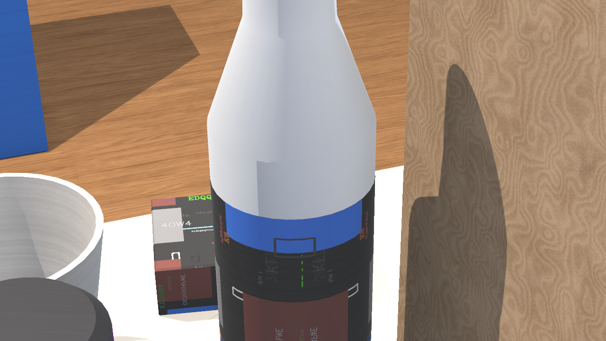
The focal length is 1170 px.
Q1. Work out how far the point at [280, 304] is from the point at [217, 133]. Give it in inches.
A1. approx 2.7 inches

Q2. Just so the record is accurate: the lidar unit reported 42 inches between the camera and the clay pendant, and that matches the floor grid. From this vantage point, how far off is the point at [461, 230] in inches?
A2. Roughly 16.5 inches.

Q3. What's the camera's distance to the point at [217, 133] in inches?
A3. Around 15.8 inches.

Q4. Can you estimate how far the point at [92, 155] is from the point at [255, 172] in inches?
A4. 59.2 inches or so.

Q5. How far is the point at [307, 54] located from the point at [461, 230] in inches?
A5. About 3.5 inches apart.

